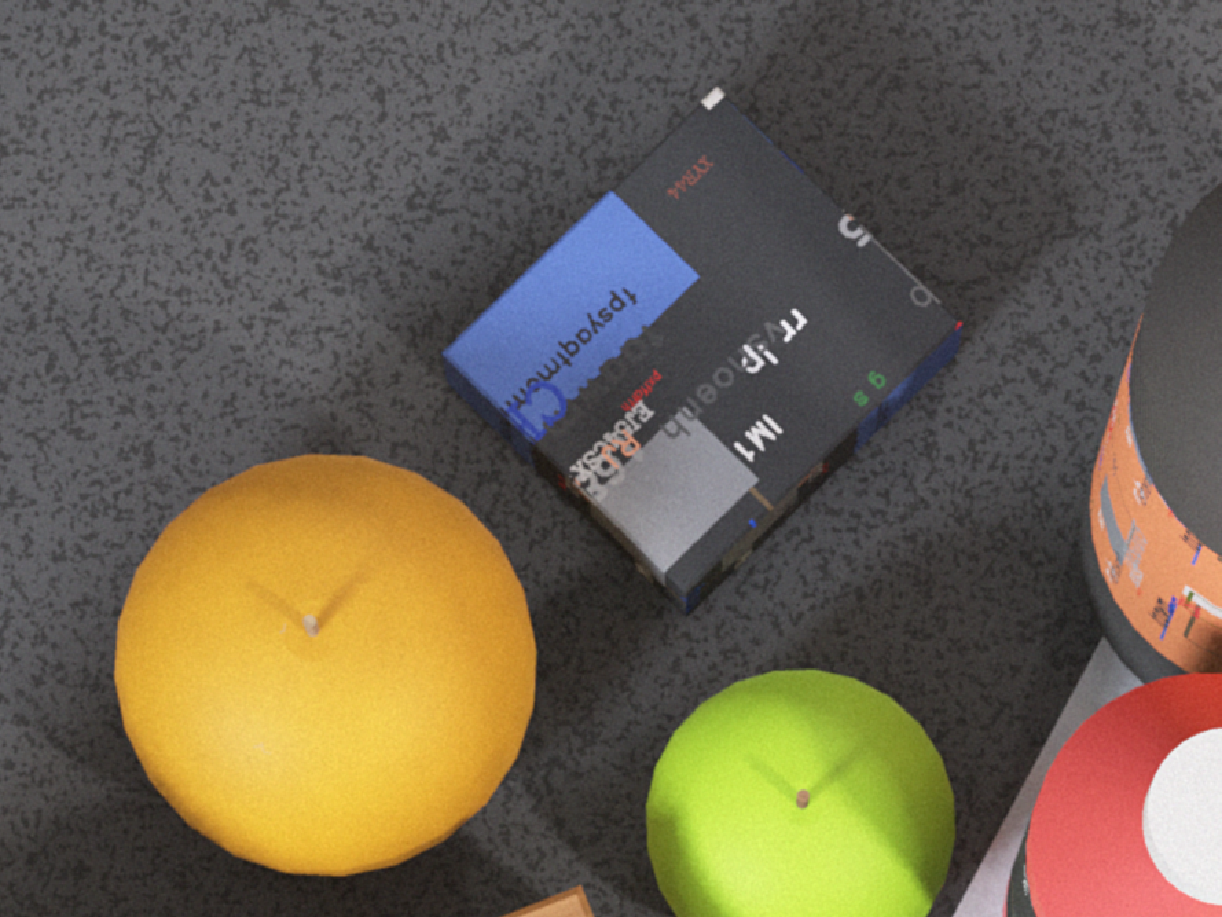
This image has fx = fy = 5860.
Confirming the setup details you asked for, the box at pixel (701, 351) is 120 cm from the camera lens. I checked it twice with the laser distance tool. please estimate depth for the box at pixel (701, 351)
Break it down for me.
Distance = 120.0 cm (as stated)
Answer: 120.0 cm
